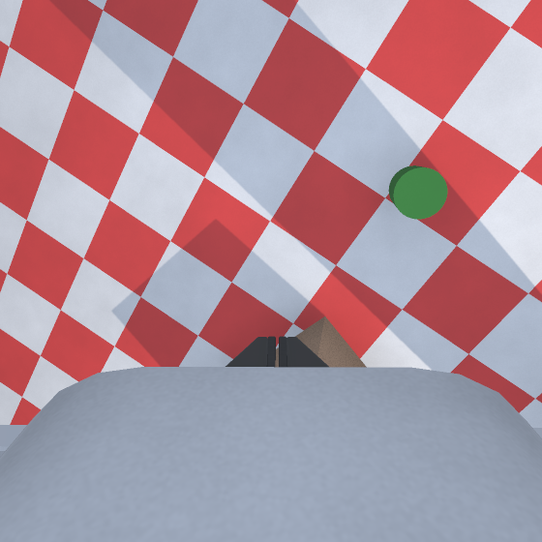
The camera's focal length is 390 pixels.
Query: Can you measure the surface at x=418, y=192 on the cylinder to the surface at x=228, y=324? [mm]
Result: 169 millimetres.
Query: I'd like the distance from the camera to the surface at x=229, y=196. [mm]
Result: 277 millimetres.
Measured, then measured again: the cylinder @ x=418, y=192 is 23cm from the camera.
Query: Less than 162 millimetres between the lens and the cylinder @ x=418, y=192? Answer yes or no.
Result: No.
